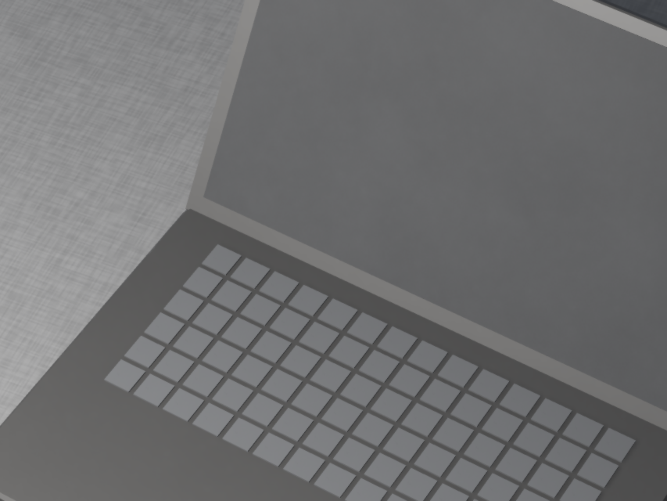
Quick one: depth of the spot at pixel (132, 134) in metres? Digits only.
1.58
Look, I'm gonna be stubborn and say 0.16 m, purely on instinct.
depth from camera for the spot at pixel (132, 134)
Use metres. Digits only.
1.58
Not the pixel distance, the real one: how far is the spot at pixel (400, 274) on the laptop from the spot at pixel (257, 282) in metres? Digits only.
0.08
